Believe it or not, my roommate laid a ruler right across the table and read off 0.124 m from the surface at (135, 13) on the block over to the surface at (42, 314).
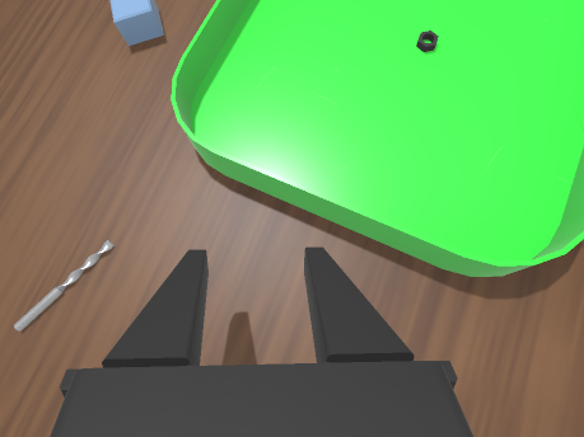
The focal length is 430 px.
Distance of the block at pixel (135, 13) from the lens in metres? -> 0.166
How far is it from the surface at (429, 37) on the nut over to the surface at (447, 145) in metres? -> 0.046
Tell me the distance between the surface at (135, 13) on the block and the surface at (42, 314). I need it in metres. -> 0.124
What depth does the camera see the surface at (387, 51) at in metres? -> 0.17
